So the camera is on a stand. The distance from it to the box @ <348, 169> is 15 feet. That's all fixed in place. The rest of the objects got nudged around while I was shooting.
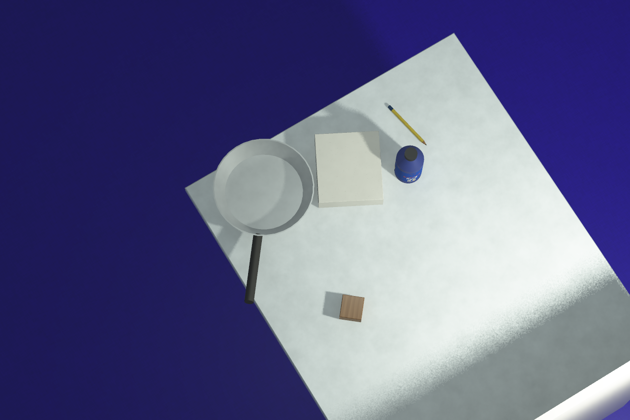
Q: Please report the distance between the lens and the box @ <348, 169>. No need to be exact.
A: 15 feet
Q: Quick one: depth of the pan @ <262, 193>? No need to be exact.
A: 15 feet
